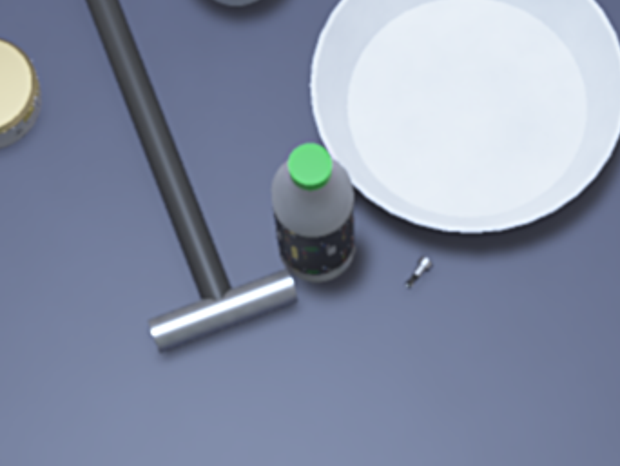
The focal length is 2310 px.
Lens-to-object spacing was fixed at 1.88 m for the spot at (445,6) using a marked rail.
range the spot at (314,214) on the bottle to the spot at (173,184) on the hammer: 0.17 m
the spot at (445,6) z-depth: 1.88 m
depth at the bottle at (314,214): 1.68 m
